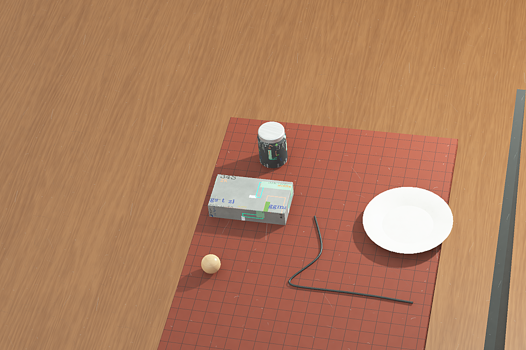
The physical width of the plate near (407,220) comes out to 0.2m.
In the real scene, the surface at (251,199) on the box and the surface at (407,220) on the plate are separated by 0.4m, point to point.
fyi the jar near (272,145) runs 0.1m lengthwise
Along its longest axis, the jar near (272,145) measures 0.1m.
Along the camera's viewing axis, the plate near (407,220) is 3m out.
